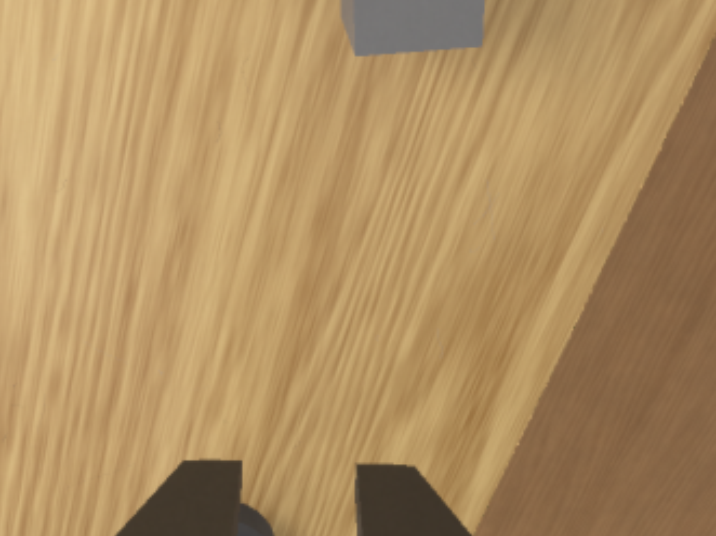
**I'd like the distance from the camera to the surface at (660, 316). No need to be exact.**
Maybe 169 cm.

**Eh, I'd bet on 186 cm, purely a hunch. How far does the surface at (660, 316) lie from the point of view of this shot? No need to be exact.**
169 cm, roughly.

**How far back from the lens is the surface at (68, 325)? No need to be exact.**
51 cm from the camera.

